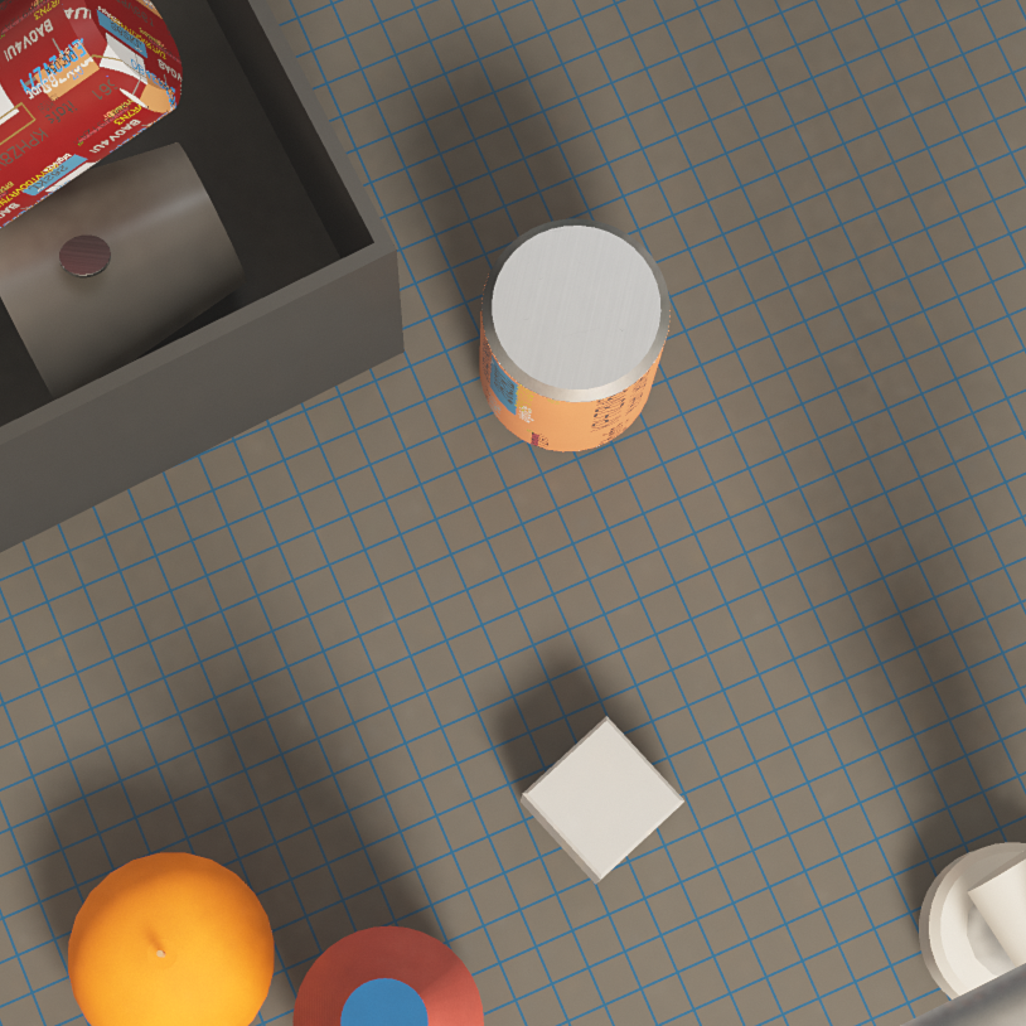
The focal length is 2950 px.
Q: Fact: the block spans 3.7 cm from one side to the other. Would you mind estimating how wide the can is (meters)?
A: about 0.056 m
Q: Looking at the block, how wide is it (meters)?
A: 0.037 m
